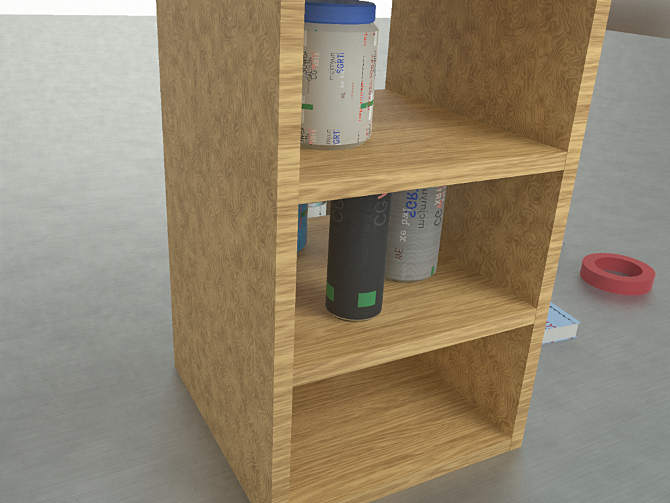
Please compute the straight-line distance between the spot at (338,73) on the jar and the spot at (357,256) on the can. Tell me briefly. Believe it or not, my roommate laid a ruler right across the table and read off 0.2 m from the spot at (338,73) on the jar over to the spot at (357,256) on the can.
From what you told me, 0.2 m.
